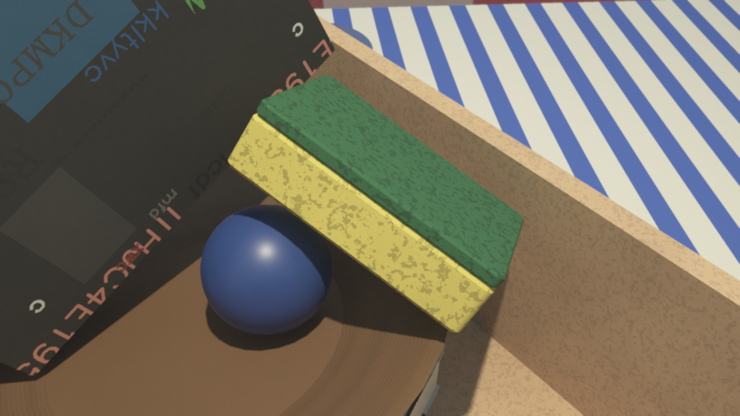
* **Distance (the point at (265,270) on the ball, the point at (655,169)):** 34 centimeters
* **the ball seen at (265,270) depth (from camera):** 29 centimeters
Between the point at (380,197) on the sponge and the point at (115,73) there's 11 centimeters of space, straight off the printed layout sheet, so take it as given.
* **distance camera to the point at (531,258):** 35 centimeters
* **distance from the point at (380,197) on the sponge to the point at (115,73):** 11 centimeters
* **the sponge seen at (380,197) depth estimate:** 27 centimeters
